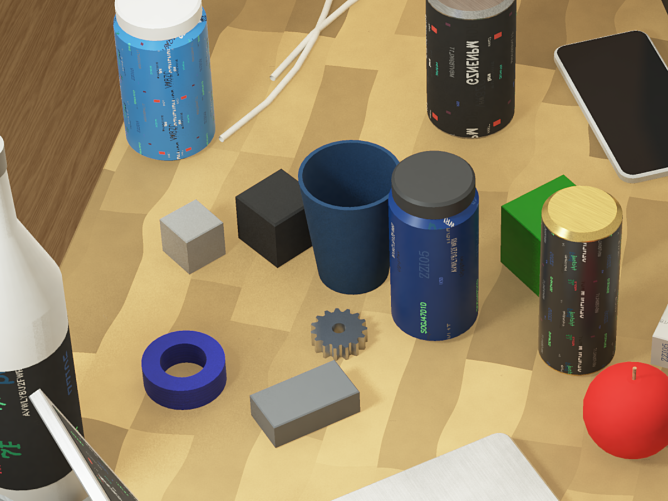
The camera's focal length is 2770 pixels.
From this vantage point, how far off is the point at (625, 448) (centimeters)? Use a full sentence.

The point at (625, 448) has a depth from the camera of 180 cm.

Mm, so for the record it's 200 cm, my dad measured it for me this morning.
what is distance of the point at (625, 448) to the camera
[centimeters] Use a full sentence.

The distance from the camera to the point at (625, 448) is 200 cm.

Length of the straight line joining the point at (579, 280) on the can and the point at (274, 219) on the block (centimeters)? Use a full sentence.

Going straight from the point at (579, 280) on the can to the point at (274, 219) on the block covers 27 cm.

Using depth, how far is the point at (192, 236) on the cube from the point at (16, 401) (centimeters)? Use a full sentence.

Between the point at (192, 236) on the cube and the point at (16, 401), the distance is 30 cm.

